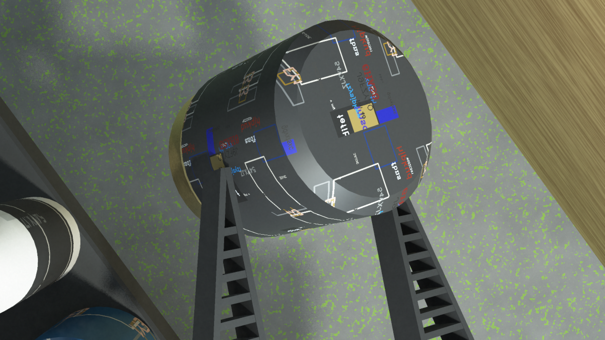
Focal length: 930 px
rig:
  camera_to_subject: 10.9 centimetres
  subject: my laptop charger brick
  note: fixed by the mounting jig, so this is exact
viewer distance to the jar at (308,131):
34.1 centimetres.
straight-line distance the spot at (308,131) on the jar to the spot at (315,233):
82.6 centimetres.
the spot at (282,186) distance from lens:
35.4 centimetres.
